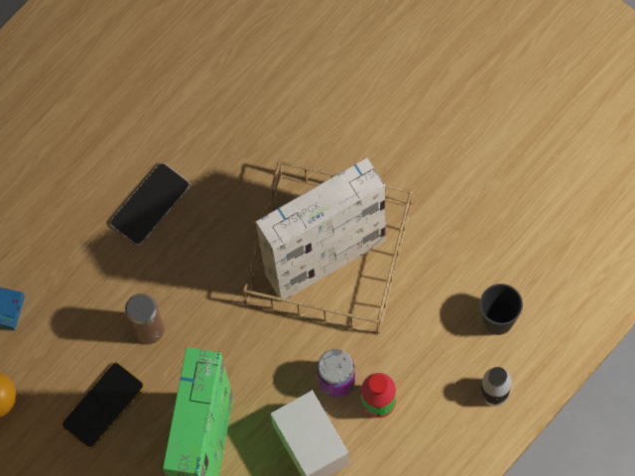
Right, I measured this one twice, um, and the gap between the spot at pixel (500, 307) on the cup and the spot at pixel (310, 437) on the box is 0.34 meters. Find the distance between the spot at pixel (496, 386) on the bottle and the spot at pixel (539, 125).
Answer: 0.42 meters.
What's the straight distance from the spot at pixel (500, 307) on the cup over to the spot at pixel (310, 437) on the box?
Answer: 0.34 meters.
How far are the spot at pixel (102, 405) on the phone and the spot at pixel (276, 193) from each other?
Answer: 0.39 meters.
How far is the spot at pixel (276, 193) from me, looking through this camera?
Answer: 3.2 meters.
